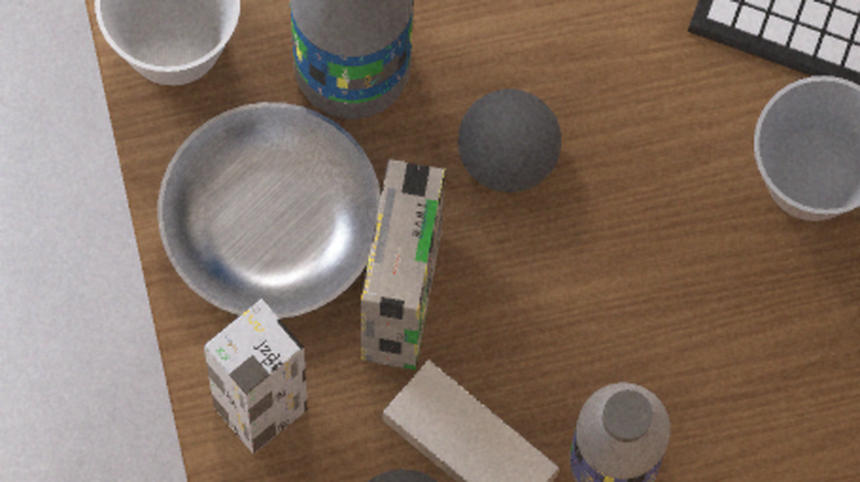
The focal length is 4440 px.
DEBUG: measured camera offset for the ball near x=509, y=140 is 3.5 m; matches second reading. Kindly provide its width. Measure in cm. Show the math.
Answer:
Distance = 350.0 cm (your figure)
Opposite edges: (473, 176), (545, 104)
Apparent size = √((545 − 473)² + (176 − 104)²) = 102 px
Actual size = distance × apparent size ÷ focal length = 350.0 × 102 ÷ 4440 = 8.0 cm
